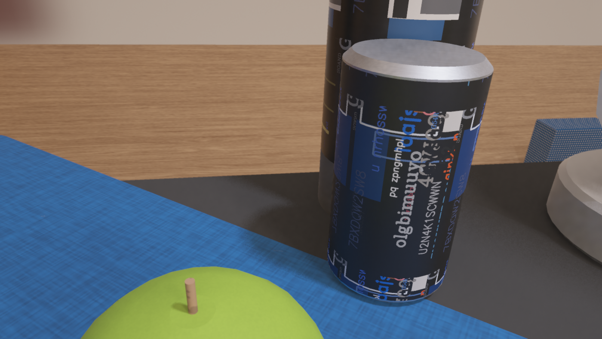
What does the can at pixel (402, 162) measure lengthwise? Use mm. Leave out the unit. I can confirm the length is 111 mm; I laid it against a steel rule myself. 111
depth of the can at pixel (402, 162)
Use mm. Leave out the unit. 156
